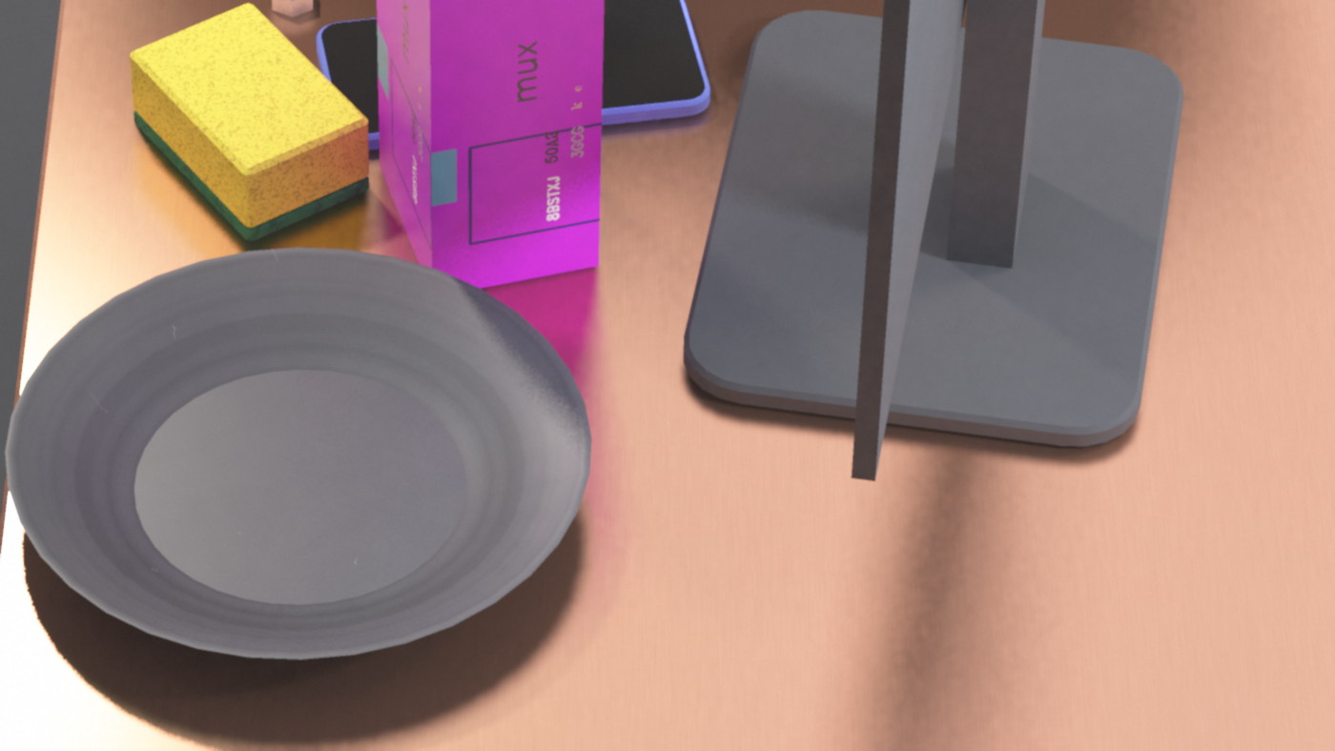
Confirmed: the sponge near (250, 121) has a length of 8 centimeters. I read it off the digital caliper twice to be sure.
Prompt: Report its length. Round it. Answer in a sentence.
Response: Along its longest axis, the sponge near (250, 121) measures 8 centimeters.

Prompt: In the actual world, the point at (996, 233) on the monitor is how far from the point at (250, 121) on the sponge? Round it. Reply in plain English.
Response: Straight-line distance, the point at (996, 233) on the monitor to the point at (250, 121) on the sponge: 25 centimeters.

